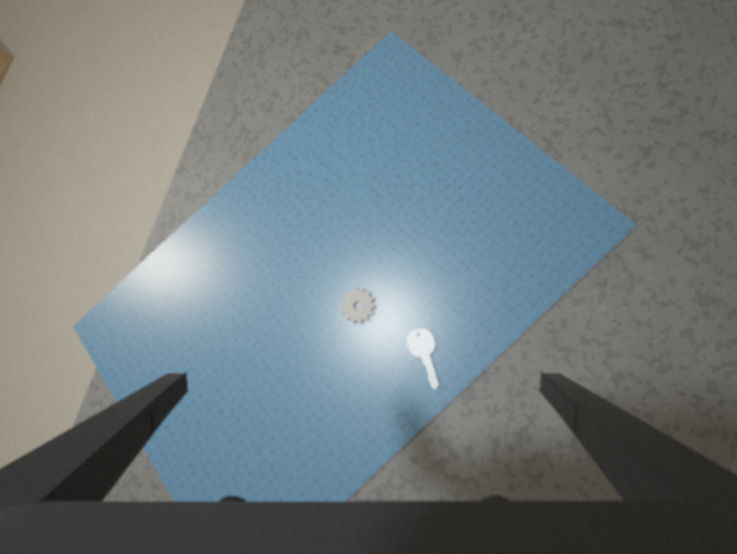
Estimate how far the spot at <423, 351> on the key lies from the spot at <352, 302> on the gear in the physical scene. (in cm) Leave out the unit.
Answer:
7.4
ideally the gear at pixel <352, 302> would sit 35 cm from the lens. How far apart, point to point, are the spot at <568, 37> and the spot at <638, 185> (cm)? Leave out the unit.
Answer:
16
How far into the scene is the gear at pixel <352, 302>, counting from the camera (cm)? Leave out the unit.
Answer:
35.7
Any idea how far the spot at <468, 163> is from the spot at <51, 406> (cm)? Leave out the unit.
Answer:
176.5
